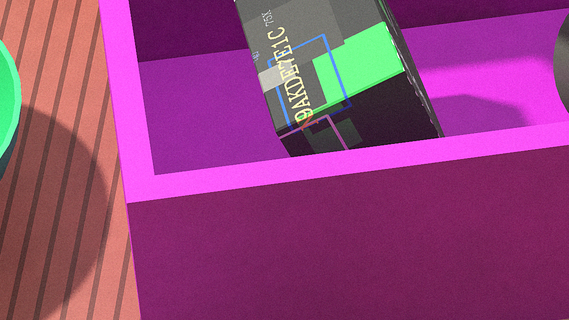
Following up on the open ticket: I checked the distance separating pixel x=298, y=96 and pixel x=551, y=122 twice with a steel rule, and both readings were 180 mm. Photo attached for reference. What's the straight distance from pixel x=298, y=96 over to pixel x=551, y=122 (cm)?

18 centimetres.

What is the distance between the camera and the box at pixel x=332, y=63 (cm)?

83.3 centimetres.

